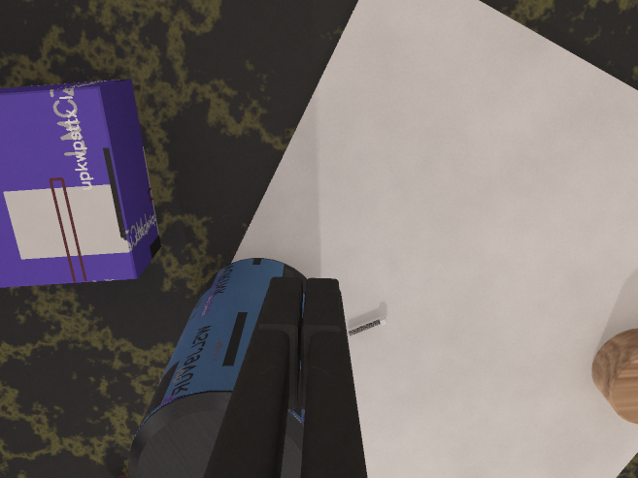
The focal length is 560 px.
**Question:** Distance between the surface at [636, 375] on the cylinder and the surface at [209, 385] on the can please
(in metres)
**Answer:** 0.227 meters.

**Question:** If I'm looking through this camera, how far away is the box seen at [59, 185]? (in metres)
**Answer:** 0.238 meters.

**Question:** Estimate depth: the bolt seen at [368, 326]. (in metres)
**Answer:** 0.302 meters.

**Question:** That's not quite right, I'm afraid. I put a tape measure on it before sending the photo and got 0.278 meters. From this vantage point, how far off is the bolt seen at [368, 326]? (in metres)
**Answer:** 0.278 meters.

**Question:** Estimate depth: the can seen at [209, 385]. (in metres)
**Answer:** 0.17 meters.

